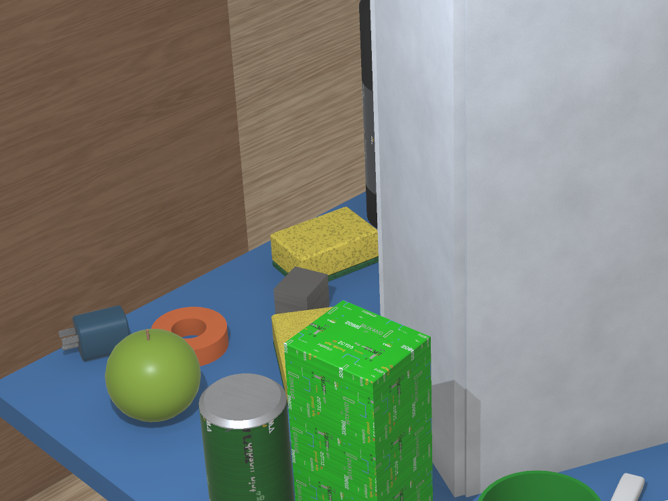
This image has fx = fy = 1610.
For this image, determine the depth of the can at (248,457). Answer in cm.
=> 119.9
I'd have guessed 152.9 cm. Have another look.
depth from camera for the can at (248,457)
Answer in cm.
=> 119.9
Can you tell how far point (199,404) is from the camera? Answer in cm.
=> 120.9
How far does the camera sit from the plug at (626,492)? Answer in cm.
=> 126.9
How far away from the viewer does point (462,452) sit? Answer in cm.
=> 126.4
